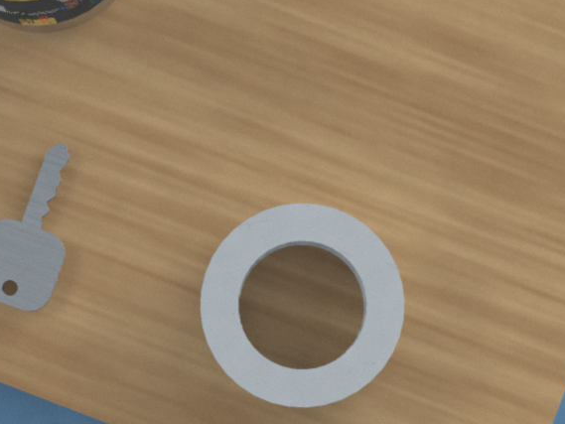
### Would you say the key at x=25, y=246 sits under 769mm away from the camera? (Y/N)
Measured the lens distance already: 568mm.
Y

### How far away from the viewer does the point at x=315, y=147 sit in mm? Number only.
573

